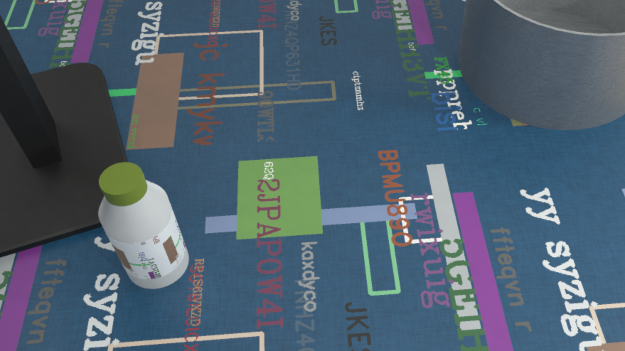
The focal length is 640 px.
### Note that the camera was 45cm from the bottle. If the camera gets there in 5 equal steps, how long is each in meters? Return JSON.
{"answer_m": 0.09}

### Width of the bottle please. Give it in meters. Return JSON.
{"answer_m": 0.047}

